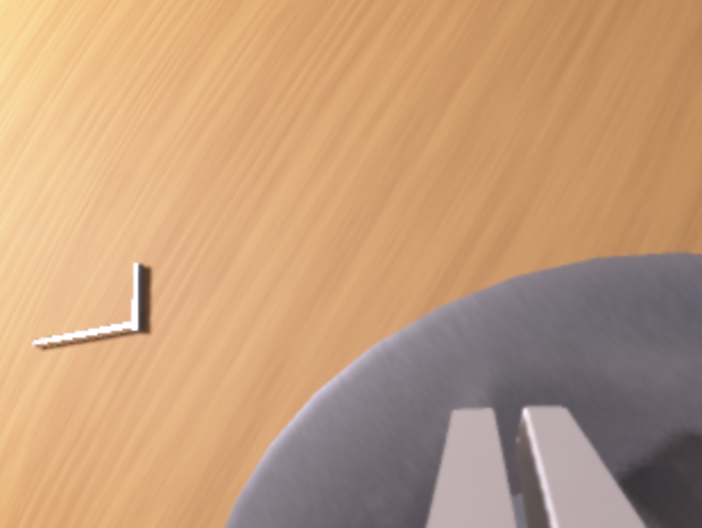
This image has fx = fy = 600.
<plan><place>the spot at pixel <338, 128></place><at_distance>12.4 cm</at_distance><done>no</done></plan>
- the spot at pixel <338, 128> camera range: 15.2 cm
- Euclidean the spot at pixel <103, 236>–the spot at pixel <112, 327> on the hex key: 3.3 cm
